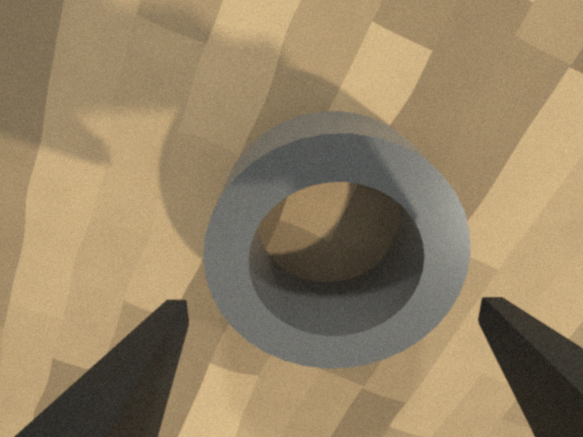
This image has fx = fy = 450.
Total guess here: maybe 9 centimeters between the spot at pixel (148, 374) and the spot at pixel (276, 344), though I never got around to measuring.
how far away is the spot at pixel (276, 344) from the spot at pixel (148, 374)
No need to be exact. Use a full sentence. A straight line from the spot at pixel (148, 374) to the spot at pixel (276, 344) would be 10 centimeters long.
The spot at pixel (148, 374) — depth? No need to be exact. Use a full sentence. The z-distance from the camera to the spot at pixel (148, 374) is 12 centimeters.
